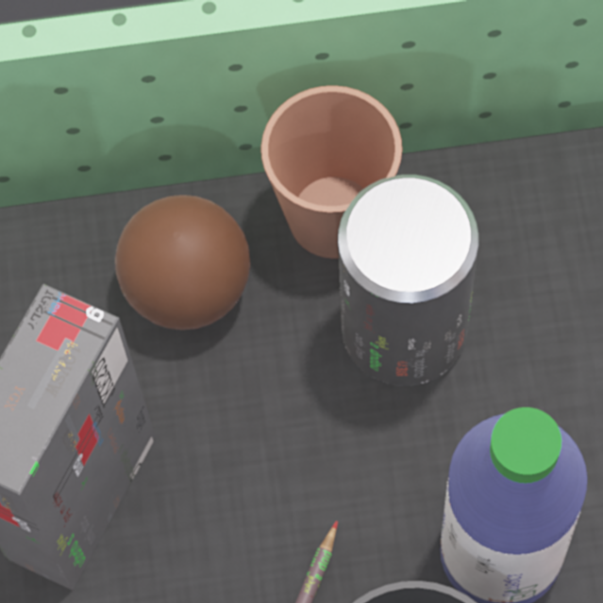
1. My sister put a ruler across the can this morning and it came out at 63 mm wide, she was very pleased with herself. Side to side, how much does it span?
63 mm.
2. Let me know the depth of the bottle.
Roughly 885 mm.
